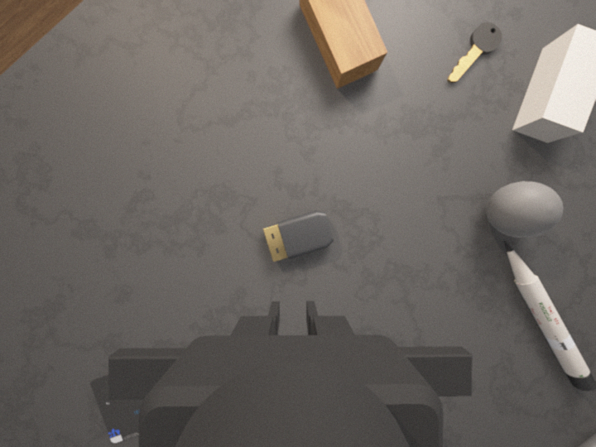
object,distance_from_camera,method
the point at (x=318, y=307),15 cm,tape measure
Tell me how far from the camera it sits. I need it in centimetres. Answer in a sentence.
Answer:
No need to estimate: it's 15 cm.
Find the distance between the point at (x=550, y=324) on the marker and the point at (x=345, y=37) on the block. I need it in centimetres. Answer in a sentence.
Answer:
I get 20 cm.
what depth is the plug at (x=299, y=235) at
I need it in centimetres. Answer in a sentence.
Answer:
The depth is 14 cm.
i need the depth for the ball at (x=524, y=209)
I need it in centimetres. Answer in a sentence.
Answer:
It's 12 cm away.
